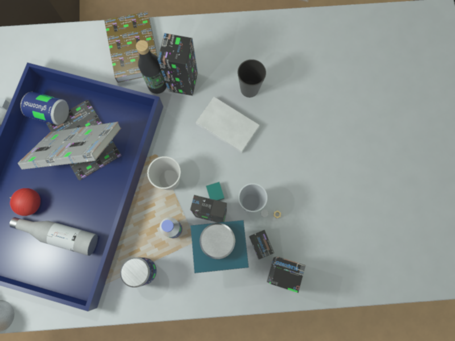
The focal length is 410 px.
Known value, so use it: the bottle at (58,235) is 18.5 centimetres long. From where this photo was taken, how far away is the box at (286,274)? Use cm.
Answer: 77.8
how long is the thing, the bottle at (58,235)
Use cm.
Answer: 18.5
